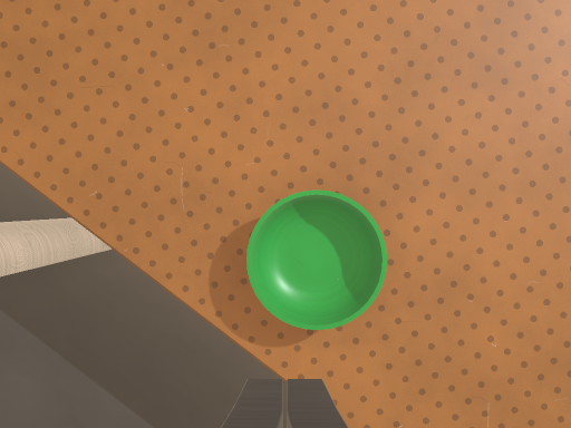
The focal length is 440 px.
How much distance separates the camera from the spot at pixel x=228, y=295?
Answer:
It's roughly 307mm from the lens.
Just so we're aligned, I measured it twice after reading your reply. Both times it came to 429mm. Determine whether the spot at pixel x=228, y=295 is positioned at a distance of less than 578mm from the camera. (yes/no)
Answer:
Yes
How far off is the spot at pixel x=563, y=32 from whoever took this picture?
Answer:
418mm from the camera.
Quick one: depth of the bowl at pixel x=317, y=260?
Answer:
It's 421mm away.
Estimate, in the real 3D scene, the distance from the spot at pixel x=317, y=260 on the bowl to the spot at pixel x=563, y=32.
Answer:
316mm
